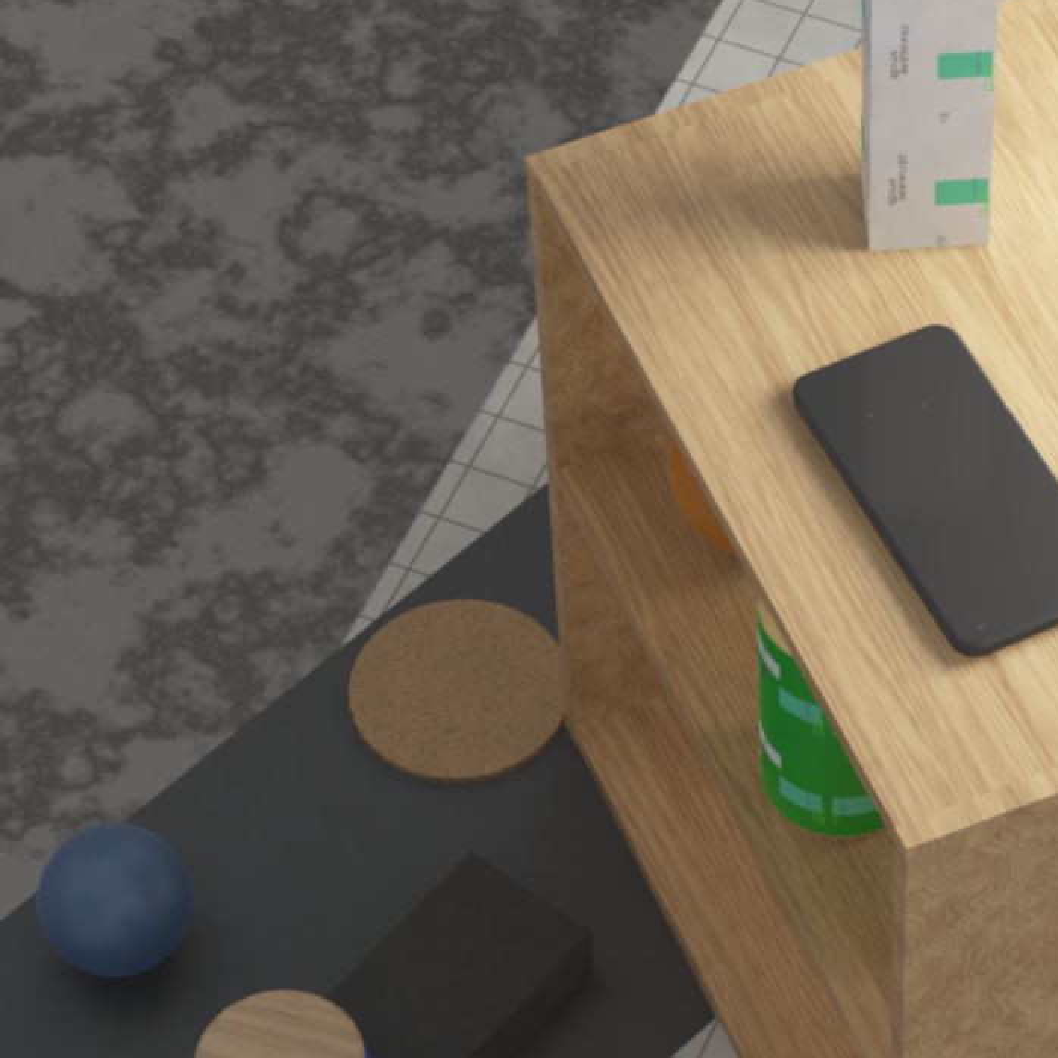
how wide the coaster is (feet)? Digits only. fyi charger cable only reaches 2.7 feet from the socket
0.3
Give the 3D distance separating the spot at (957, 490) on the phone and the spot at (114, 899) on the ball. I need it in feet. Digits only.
1.6
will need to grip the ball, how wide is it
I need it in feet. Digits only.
0.2
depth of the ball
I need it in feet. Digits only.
7.4
